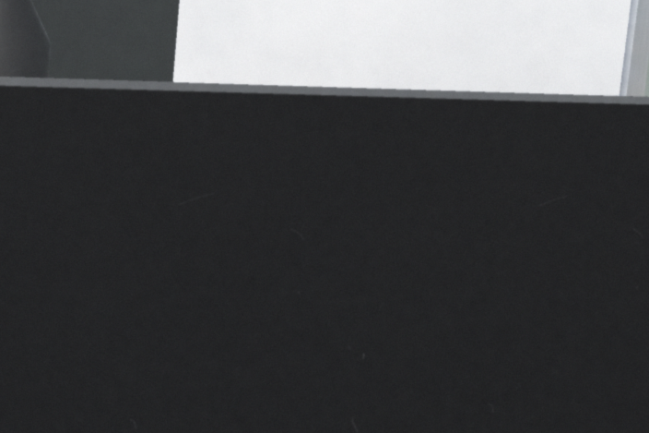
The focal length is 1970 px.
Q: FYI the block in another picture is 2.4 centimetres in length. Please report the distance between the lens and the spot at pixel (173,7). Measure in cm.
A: 459.6
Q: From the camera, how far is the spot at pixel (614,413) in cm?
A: 83.1
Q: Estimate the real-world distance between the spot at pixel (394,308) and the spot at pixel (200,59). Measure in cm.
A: 31.6
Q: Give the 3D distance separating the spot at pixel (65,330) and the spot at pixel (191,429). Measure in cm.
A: 6.6
